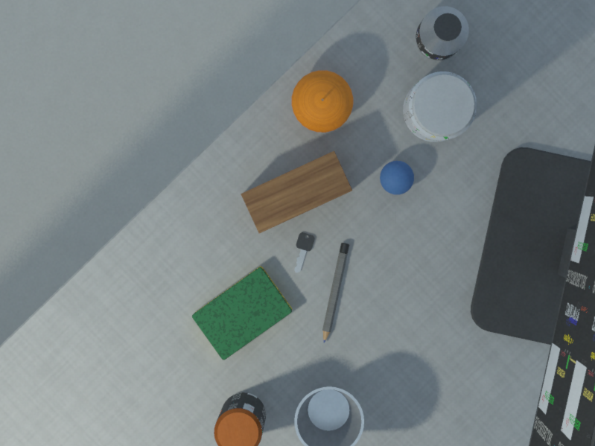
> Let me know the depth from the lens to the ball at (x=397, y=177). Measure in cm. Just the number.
181
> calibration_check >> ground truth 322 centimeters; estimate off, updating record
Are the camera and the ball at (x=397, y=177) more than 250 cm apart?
yes
